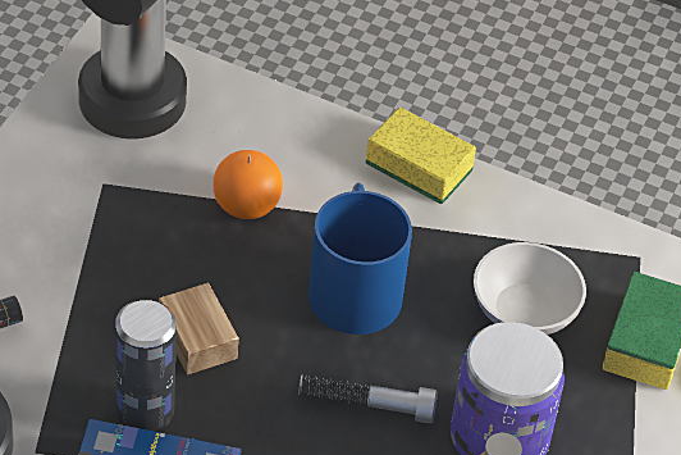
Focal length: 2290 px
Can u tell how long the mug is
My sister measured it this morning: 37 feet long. I think there's been a mix-up: it looks like 0.4 feet, not 37 feet.
